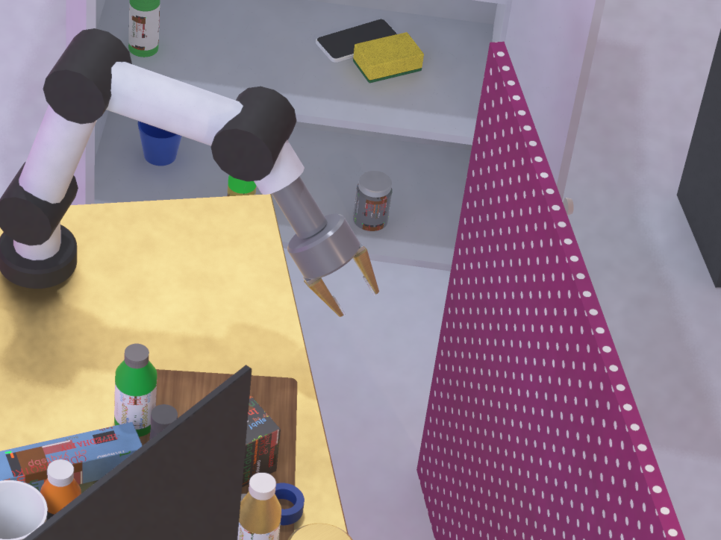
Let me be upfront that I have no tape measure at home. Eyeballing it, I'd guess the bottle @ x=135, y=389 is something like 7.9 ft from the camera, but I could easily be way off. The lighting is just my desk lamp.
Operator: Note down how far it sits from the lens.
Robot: The depth is 8.7 ft.
